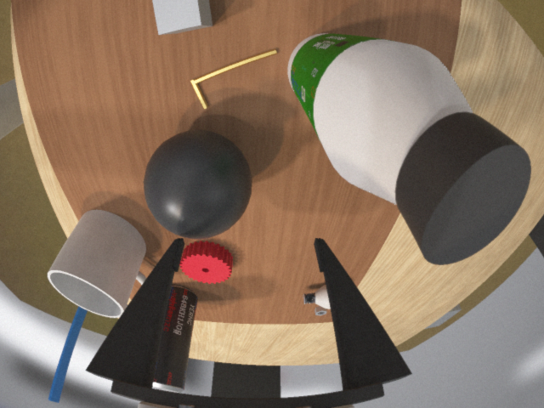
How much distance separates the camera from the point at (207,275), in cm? 23.7 cm
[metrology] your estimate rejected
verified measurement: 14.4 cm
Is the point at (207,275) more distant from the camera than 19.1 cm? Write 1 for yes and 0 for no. 0
